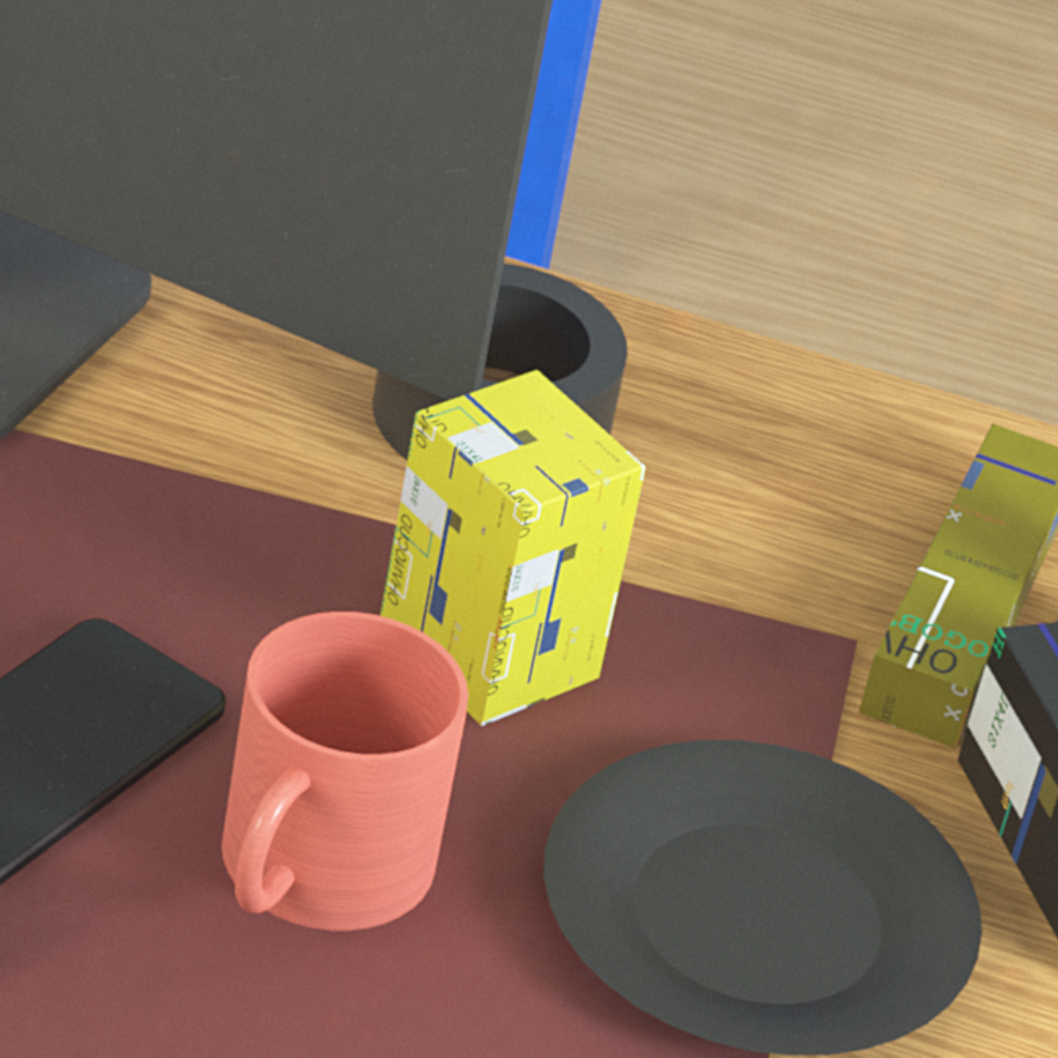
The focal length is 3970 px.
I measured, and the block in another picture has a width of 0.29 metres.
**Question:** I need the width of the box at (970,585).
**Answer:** Somewhere near 0.05 metres.

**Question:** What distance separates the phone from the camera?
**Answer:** Approximately 1.58 metres.

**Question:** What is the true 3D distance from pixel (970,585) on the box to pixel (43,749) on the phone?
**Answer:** Approximately 0.41 metres.

